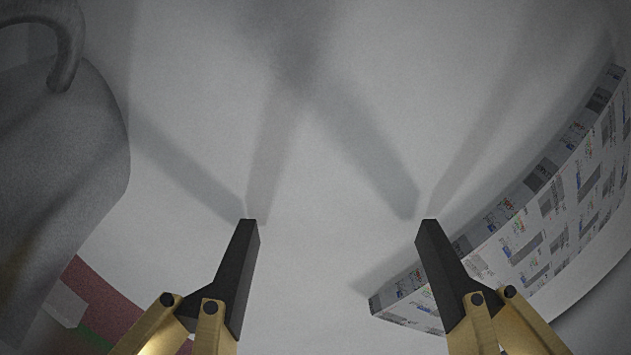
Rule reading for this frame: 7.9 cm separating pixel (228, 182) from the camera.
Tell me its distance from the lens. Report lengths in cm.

7.9 cm

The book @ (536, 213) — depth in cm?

7.8 cm

